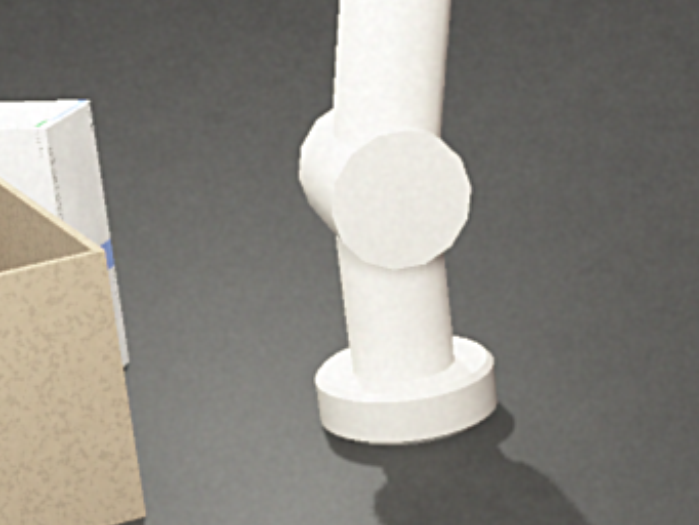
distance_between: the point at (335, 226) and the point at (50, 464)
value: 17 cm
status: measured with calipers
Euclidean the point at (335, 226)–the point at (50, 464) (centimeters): 17
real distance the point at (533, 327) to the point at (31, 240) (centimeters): 28
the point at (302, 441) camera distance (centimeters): 116
